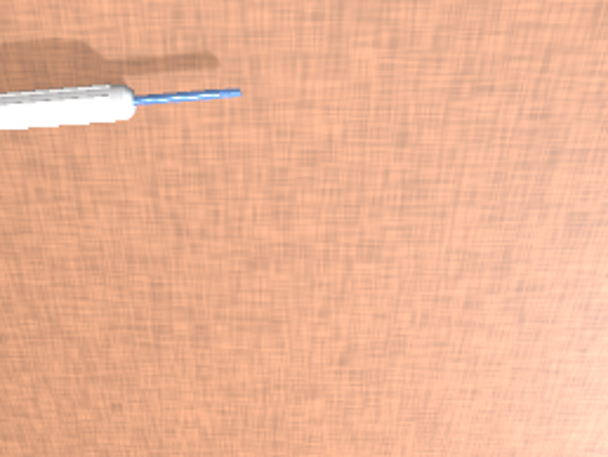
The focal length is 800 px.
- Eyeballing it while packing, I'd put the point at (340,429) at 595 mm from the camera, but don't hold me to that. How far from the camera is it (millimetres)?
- 519 mm
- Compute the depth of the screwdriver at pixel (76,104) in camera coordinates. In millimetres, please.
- 368 mm
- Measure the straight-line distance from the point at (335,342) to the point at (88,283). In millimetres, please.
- 150 mm
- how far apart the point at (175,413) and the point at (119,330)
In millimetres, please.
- 77 mm
